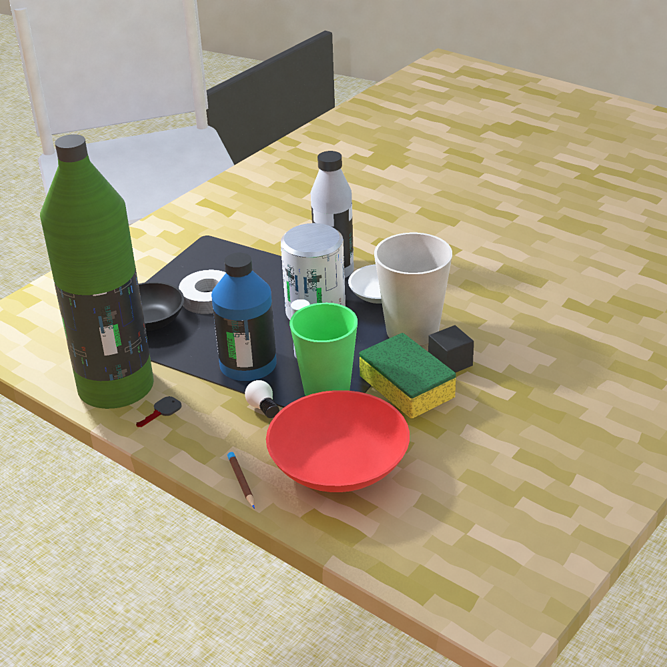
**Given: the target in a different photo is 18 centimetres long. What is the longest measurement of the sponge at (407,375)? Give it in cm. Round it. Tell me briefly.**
The longest visible dimension of the sponge at (407,375) is 10 centimetres.

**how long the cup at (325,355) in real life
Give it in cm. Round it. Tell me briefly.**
Along its longest axis, the cup at (325,355) measures 10 centimetres.

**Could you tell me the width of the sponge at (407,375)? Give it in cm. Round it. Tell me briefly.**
Edge to edge, the sponge at (407,375) spans 7 centimetres.

